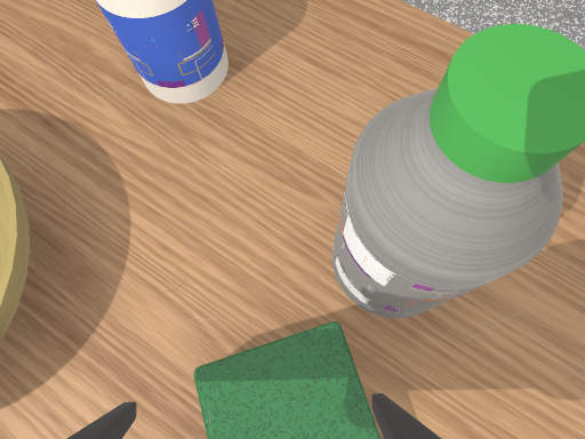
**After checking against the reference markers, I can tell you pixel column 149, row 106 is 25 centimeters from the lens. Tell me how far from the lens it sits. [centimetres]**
25 cm

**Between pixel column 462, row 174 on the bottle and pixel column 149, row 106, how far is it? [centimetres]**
20.9 cm

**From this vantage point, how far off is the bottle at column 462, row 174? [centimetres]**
9.3 cm

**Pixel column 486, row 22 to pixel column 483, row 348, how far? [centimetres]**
138.6 cm

